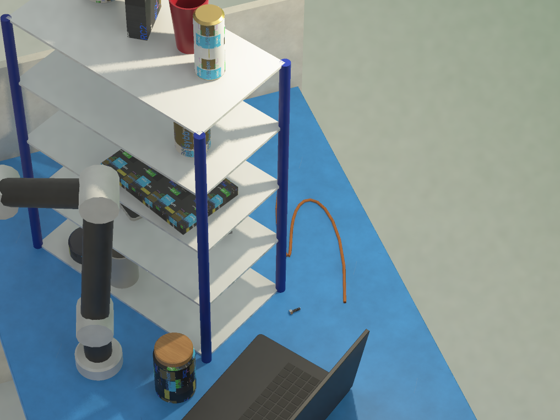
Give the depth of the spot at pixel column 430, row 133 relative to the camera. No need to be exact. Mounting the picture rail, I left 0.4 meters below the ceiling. 4.8 meters.
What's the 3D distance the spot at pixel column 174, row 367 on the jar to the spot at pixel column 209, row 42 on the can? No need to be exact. 0.7 meters.
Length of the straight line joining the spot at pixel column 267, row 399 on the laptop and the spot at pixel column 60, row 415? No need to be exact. 0.4 meters.
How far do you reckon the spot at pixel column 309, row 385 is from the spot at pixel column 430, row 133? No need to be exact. 1.7 meters.
